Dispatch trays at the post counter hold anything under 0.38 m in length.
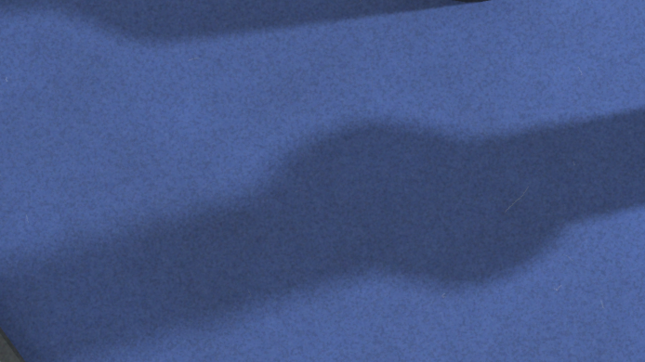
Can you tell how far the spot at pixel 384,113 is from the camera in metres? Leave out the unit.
1.95
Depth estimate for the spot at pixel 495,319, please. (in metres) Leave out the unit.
1.91
